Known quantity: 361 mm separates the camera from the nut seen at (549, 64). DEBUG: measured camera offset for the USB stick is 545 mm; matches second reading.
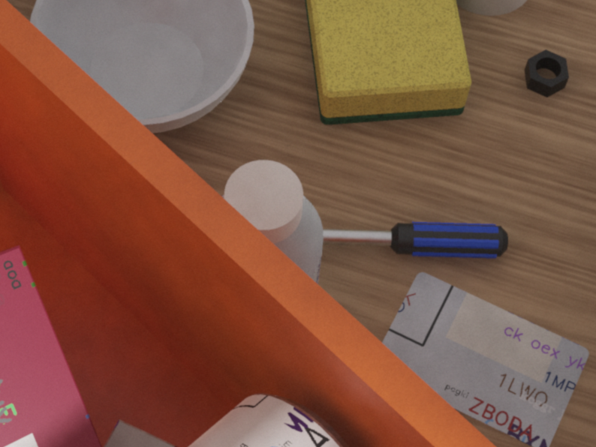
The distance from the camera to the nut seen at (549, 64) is 361 mm.
